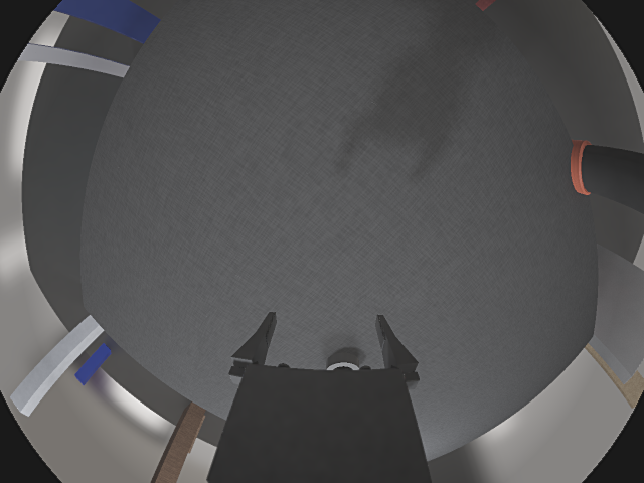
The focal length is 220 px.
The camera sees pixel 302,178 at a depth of 8.1 in.
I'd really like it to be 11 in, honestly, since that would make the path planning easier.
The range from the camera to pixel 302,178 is 8.1 in.
